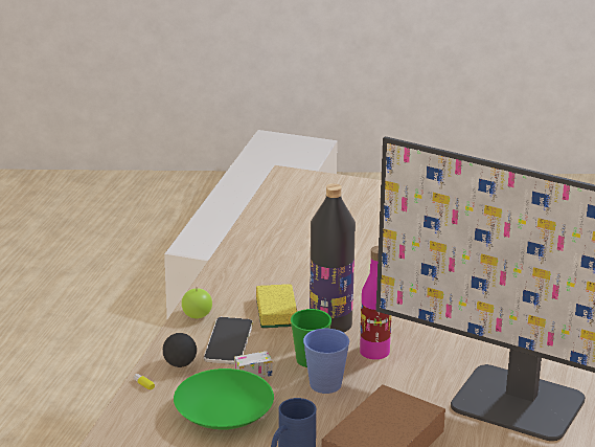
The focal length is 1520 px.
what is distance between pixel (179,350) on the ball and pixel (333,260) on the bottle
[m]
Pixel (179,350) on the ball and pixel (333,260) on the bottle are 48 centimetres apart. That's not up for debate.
0.48 metres
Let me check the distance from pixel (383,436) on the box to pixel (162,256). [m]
about 3.24 metres
